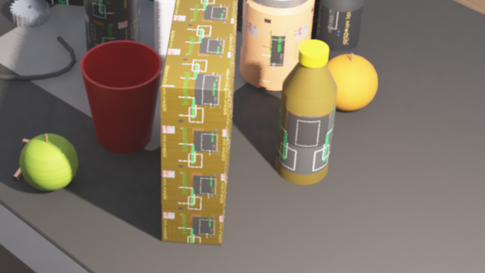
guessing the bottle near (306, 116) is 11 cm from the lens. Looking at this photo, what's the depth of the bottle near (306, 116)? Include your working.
True span ≈ 5.6 cm
Edges: (280, 109), (334, 115)
Span in pixels = √((334 − 280)² + (115 − 109)²) = 54 px
Focal length ≈ 1090 px
Depth = focal length × true span ÷ span in pixels = 1090 × 5.6 ÷ 54 = 113.0 cm
